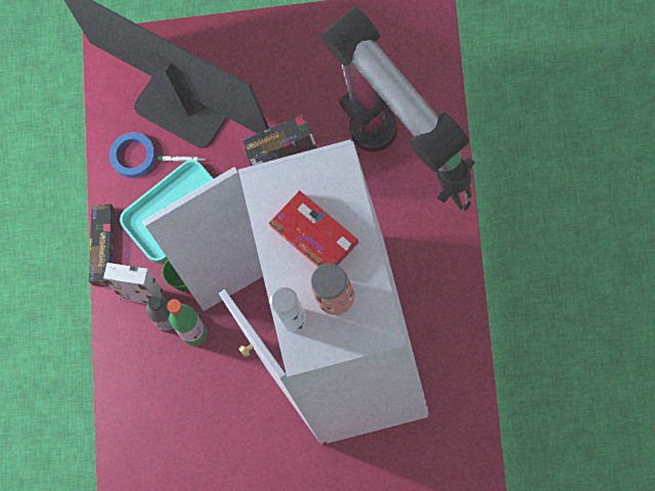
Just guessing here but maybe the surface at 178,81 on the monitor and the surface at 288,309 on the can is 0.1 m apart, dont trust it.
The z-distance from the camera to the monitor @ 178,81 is 4.24 m.
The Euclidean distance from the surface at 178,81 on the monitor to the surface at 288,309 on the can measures 0.99 m.
